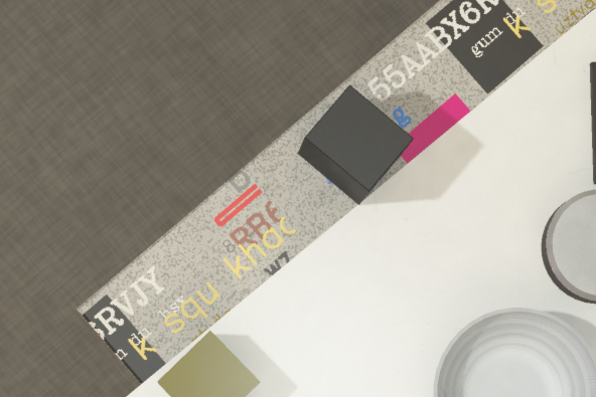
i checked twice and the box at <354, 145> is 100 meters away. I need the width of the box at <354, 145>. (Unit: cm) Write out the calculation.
100 meters can't be right, so I'll go by the picture.
Depth ≈ 182.4 cm
Endpoints: (322, 117), (386, 171)
Size in the image = √((386 - 322)² + (171 - 117)²) = 84 px
Focal length ≈ 2520 px
Physical size = depth × size in the image / focal length = 182.4 × 84 / 2520 = 6.1 cm
